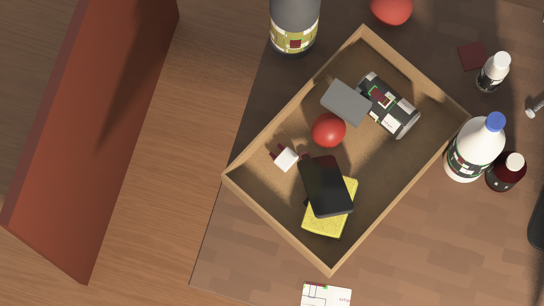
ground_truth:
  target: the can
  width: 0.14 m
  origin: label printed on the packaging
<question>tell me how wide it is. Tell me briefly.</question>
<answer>0.14 m</answer>
